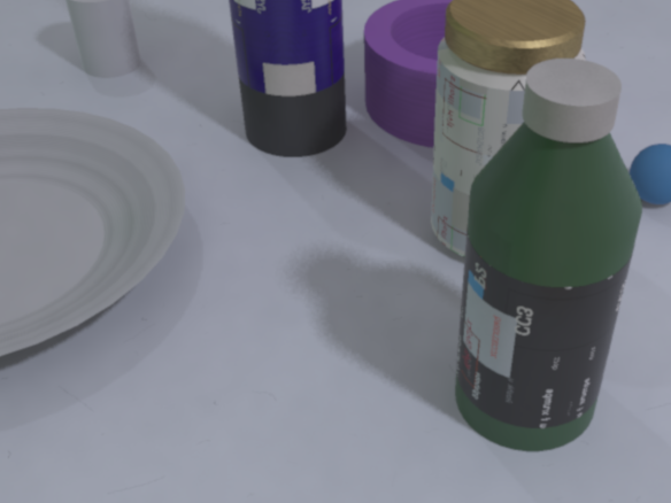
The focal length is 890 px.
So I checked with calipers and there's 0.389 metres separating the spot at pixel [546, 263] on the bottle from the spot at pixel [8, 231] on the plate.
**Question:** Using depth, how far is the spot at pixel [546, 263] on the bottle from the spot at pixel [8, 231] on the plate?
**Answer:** 0.389 metres.

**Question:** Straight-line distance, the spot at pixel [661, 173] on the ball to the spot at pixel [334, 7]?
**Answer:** 0.254 metres.

